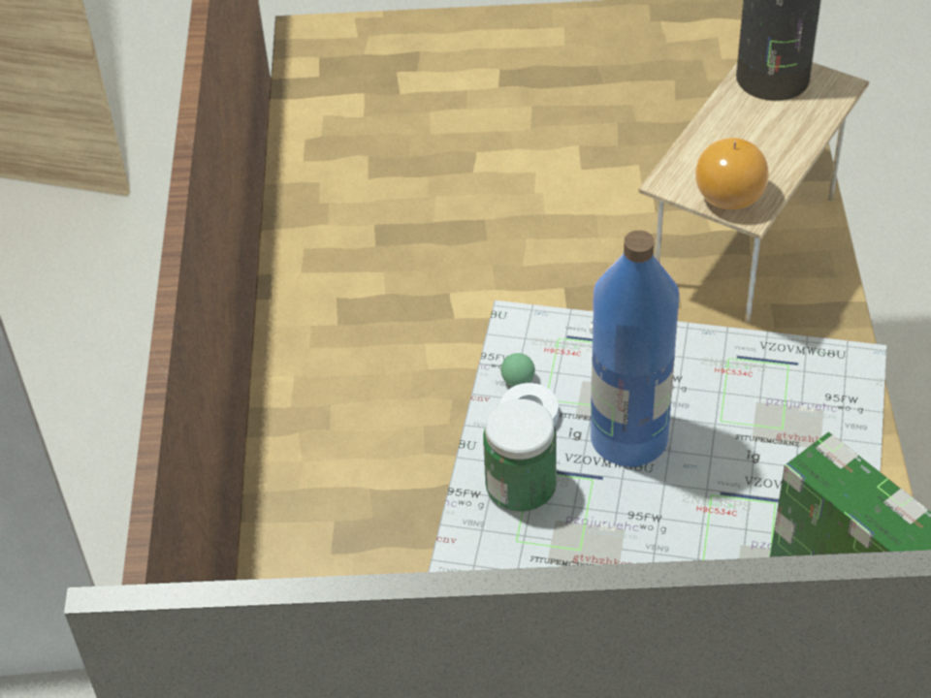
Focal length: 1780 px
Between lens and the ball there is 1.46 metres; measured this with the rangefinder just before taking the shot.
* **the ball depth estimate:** 1.46 metres.
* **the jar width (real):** 0.05 metres.
